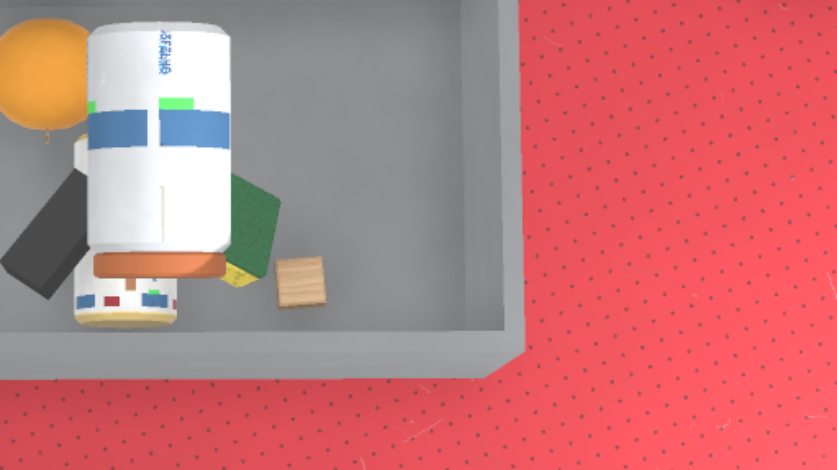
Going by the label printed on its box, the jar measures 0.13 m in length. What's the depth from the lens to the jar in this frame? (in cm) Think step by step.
Physical size = 13.0 cm (given)
Edges: (158, 22), (158, 277)
Apparent size = 277 − 22 = 255 px
Focal length ≈ 2790 px
Depth = focal length × physical size / apparent size = 2790 × 13.0 / 255 = 142.2 cm
